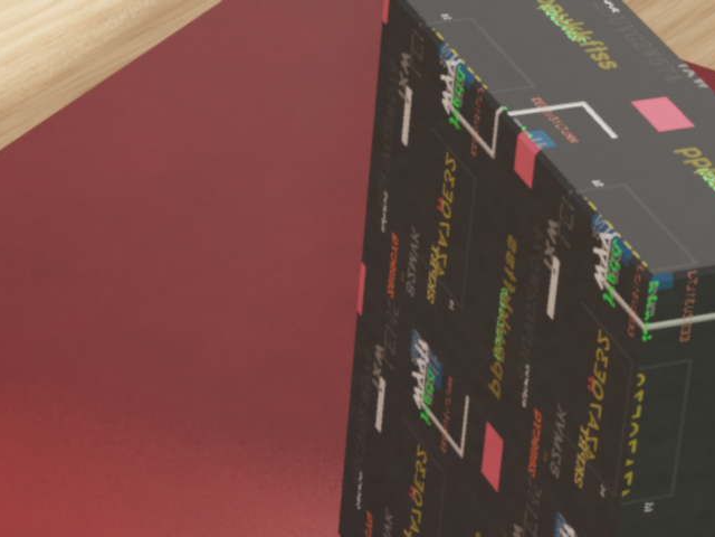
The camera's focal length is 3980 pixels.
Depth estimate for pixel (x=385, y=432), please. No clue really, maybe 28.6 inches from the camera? 25.4 inches
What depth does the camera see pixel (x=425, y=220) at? 24.3 inches
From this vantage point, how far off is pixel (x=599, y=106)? 23.2 inches
